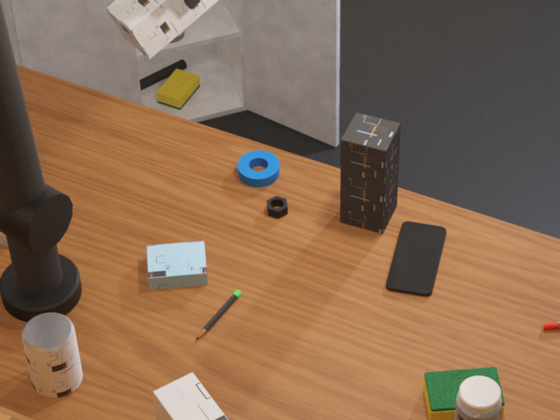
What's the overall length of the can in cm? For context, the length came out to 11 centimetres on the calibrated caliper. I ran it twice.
11 centimetres
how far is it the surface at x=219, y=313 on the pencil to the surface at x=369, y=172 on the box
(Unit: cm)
28 centimetres
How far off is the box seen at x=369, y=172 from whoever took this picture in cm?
203 centimetres
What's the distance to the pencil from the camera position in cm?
199 centimetres
